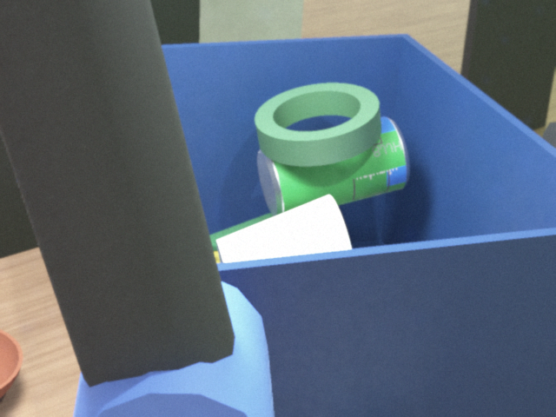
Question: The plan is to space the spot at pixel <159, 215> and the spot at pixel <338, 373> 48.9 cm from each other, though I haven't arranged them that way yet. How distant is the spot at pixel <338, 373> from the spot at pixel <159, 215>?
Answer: About 24.8 cm.

